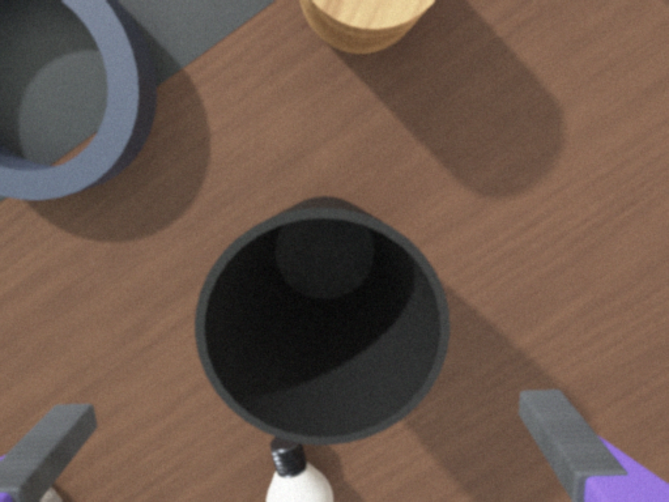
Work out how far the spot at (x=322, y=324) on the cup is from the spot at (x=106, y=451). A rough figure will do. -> That's roughly 15 centimetres.
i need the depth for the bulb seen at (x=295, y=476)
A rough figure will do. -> It's roughly 26 centimetres from the lens.
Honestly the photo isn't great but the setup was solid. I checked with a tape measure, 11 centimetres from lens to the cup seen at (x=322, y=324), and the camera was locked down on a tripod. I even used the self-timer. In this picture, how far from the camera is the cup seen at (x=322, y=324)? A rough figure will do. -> The camera is 11 centimetres from the cup seen at (x=322, y=324).
